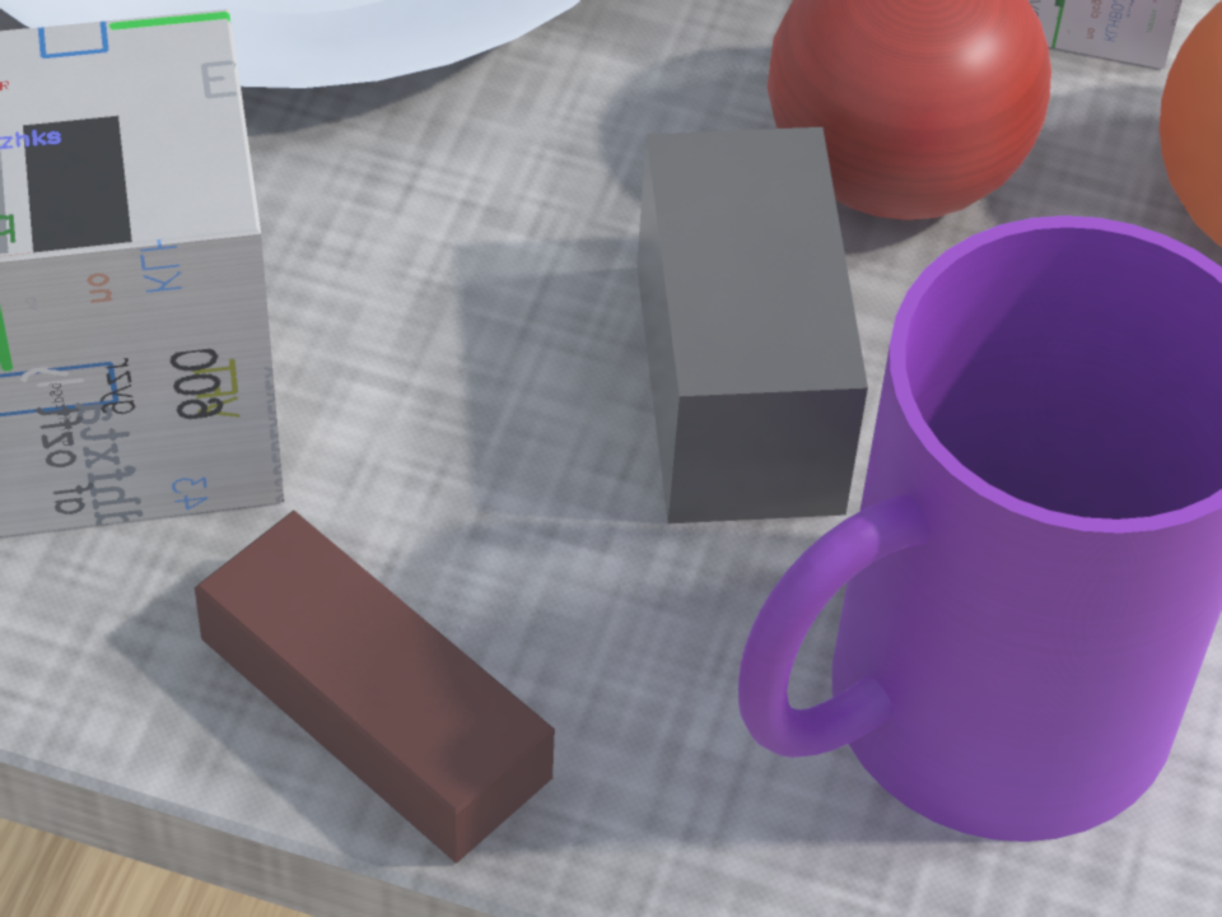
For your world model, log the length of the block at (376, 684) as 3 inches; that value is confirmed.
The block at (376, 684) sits 23 inches from the camera.
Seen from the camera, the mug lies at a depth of 20 inches.
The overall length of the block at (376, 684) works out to 3 inches.
